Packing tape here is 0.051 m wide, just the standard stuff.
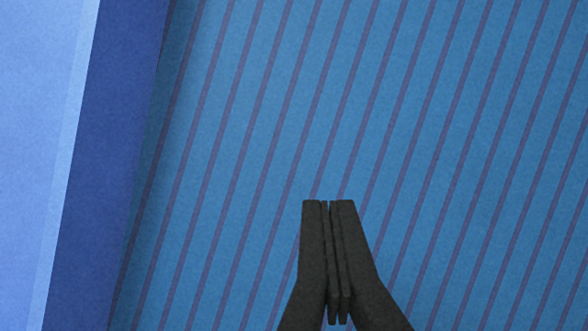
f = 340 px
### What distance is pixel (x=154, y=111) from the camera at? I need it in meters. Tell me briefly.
Pixel (x=154, y=111) has a depth from the camera of 0.193 m.

